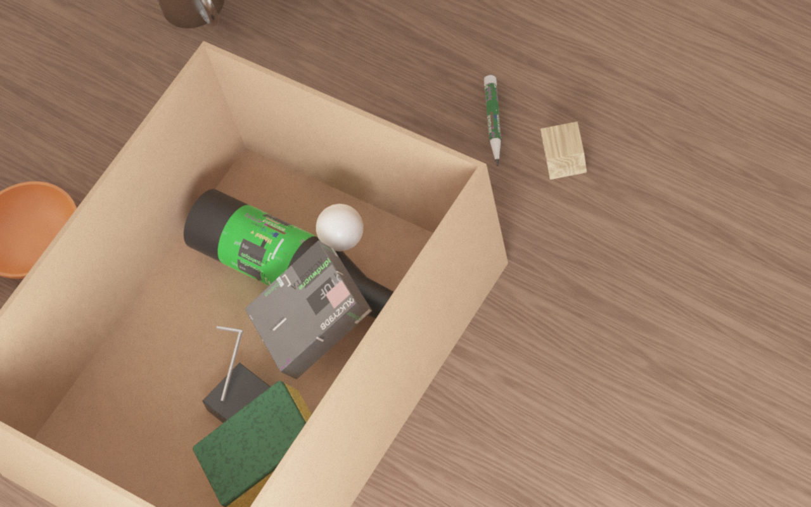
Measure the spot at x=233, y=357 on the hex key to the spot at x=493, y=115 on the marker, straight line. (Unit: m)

About 0.35 meters

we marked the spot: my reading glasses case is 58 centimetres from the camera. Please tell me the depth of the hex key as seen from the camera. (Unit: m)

About 1.81 meters

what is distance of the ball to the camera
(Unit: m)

About 1.8 meters

